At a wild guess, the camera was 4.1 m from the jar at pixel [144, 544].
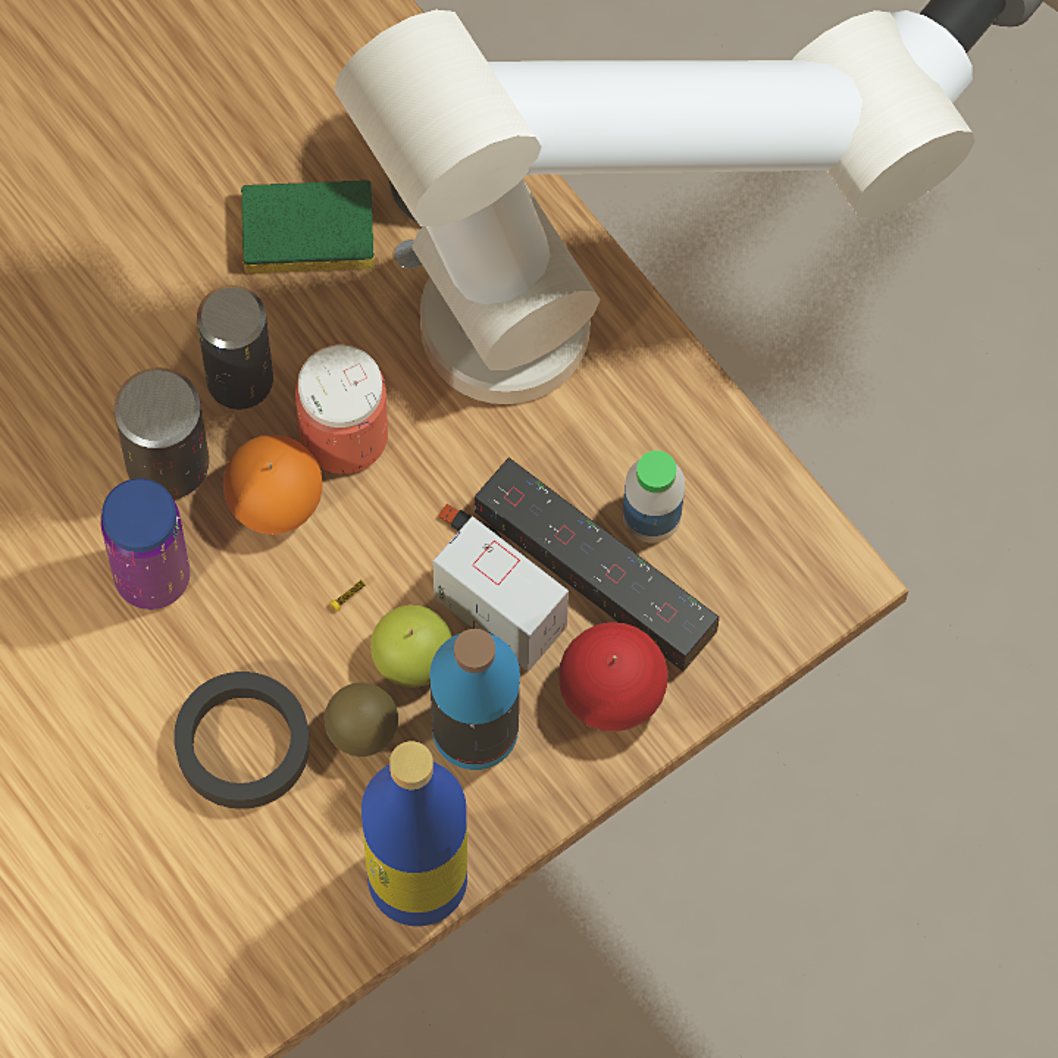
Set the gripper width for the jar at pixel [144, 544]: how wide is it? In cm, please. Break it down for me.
Depth ≈ 328.3 cm
Endpoints: (107, 551), (182, 536)
Size in the image = √((182 − 107)² + (551 − 536)²) = 76 px
Focal length ≈ 4370 px
Real size = depth × size in the image ÷ focal length = 328.3 × 76 ÷ 4370 = 5.7 cm
